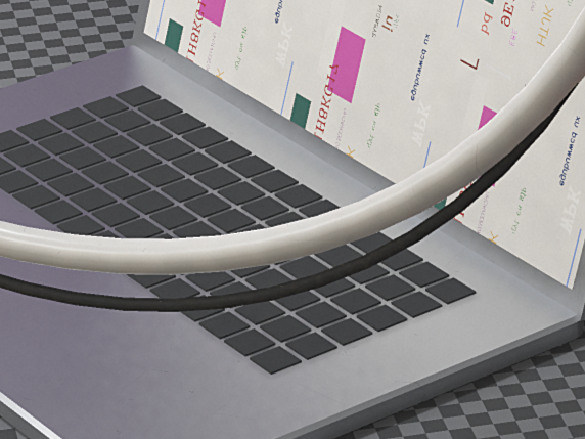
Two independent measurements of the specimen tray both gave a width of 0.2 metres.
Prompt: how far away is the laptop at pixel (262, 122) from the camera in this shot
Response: I'd say 1.75 metres.

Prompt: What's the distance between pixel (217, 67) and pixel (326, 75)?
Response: The distance is about 0.08 metres.

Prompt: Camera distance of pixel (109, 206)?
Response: Looks like 1.68 metres.

